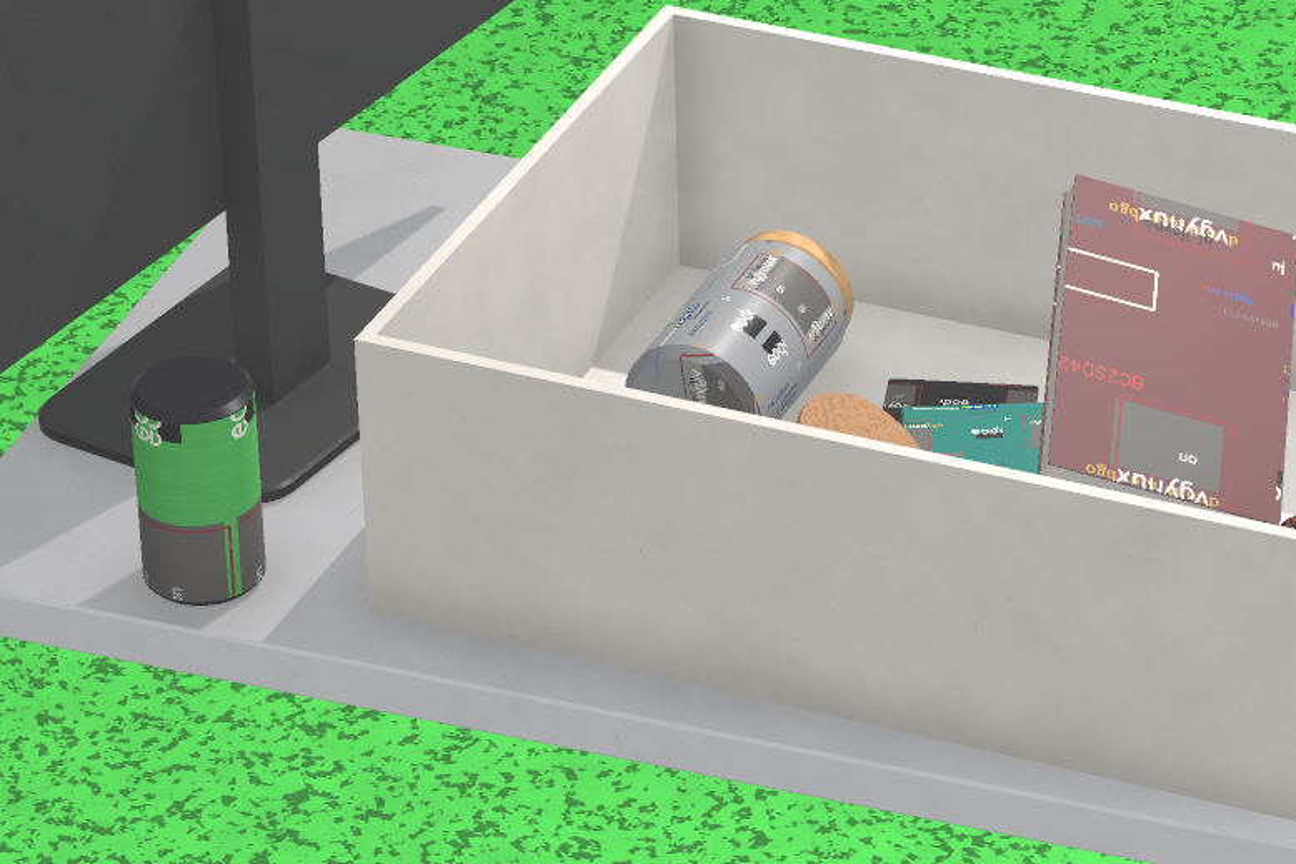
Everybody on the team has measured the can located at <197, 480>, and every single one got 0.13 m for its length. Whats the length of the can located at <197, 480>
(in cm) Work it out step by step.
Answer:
Actual span = 13.0 cm (from the question)
Answer: 13.0 cm
